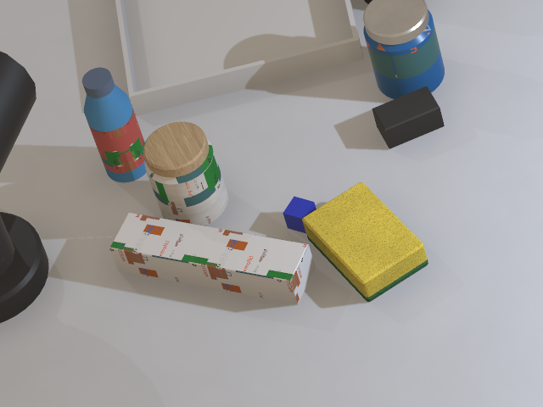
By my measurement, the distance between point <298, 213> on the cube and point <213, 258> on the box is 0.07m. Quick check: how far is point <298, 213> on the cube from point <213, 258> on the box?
It's 0.07m, as stated.
